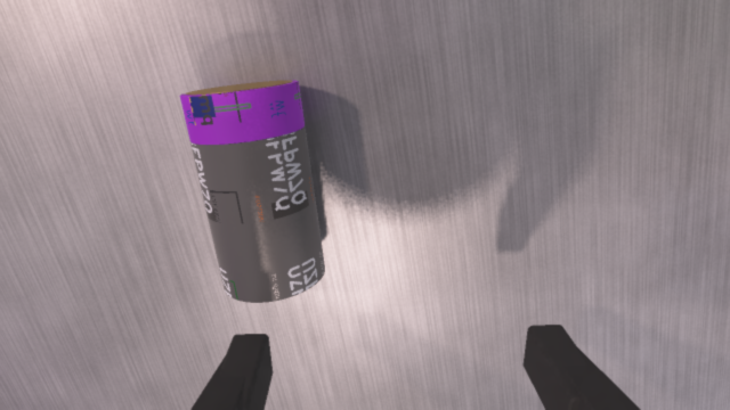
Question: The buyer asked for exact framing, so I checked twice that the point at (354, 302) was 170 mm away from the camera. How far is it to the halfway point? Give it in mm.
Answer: 85 mm

